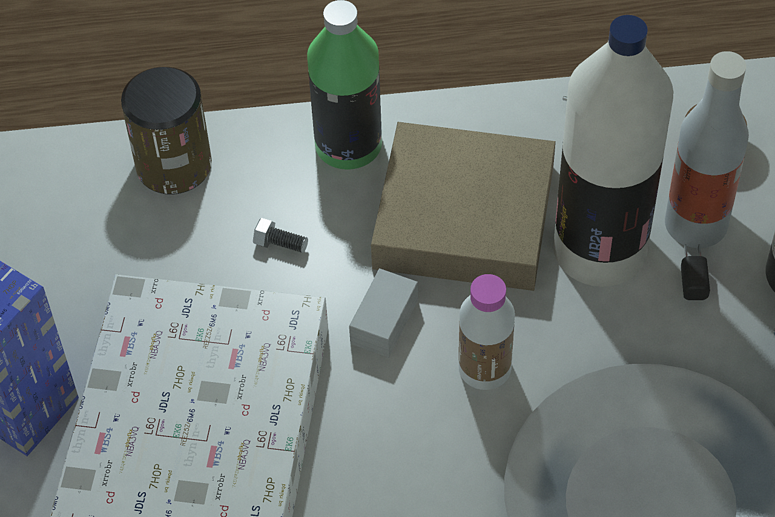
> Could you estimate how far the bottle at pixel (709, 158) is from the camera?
1.6 m
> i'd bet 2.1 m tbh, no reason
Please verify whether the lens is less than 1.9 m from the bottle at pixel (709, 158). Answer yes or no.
Yes
